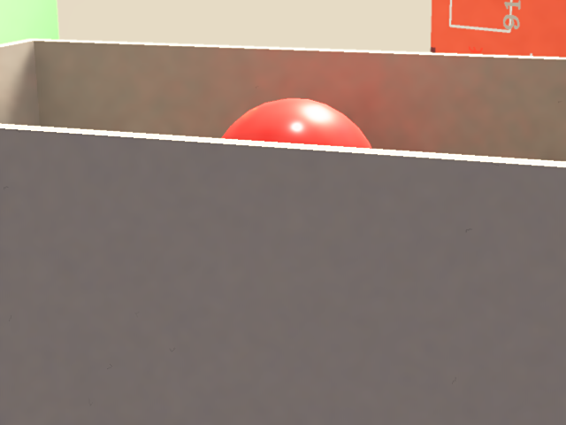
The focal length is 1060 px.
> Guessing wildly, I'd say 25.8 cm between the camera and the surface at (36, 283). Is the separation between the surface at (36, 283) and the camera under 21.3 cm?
no
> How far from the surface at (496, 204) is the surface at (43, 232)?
around 13 cm
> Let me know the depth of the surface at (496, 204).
around 25.6 cm
